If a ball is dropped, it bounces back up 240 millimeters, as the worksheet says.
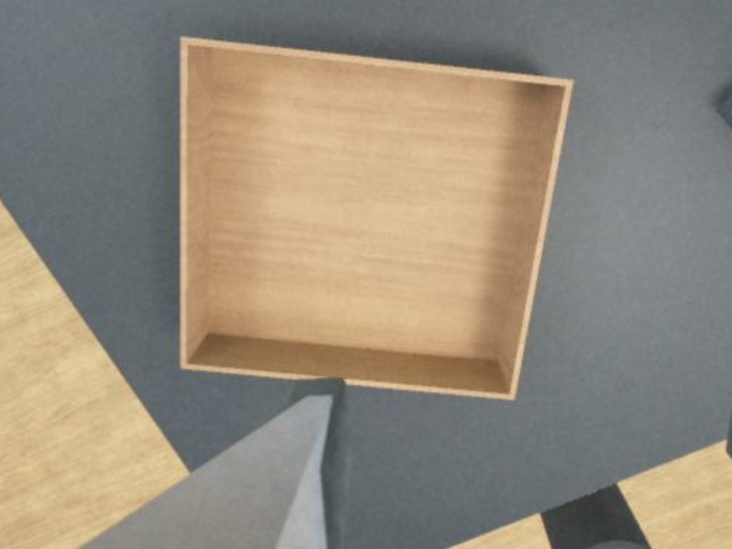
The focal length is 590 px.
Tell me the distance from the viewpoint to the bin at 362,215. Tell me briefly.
About 453 millimeters.

